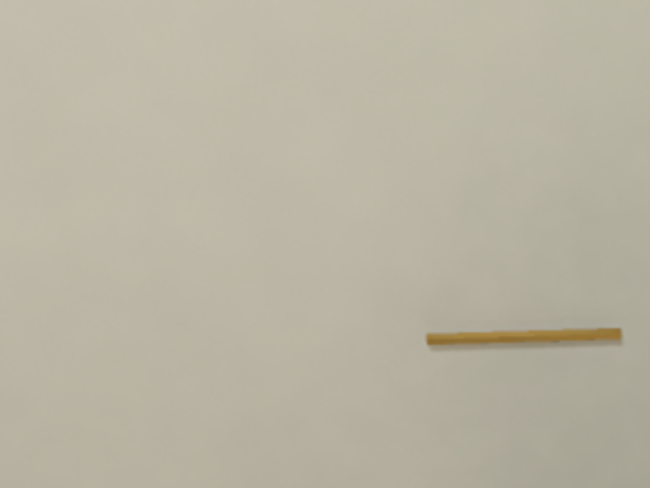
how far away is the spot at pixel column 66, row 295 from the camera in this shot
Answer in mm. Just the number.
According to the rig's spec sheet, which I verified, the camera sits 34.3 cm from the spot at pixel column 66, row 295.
343
